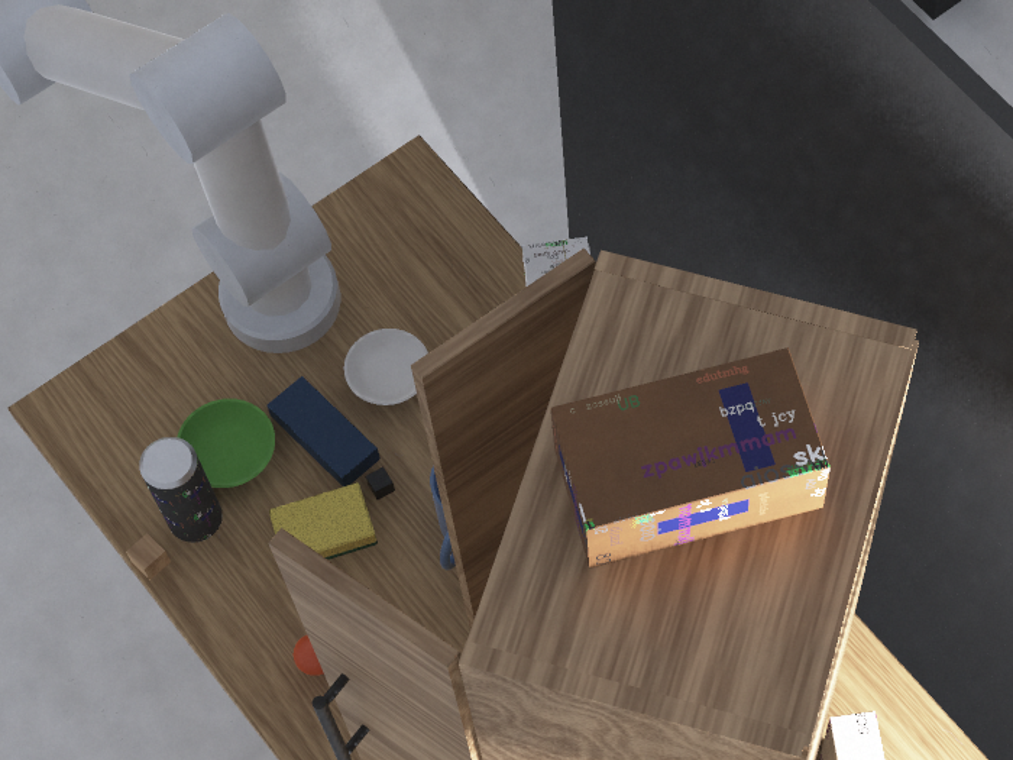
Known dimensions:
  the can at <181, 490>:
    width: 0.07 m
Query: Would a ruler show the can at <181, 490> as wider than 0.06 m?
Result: Yes
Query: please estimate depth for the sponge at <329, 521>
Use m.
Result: ~2.84 m
